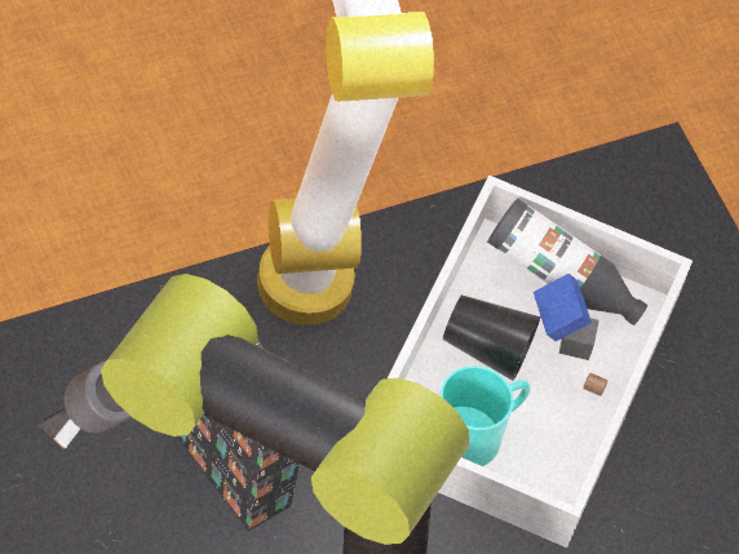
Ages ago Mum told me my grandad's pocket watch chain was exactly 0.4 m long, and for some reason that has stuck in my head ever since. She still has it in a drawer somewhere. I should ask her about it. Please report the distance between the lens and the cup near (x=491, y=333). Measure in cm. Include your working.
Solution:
Actual size ~ 6.7 cm
Edge pixels: (477, 359), (500, 306)
Apparent size = sqrt((500 - 477)**2 + (359 - 306)**2) = 58 px
Focal length ~ 3110 px
Depth = focal length * actual size / apparent size = 3110 * 6.7 / 58 = 359.3 cm
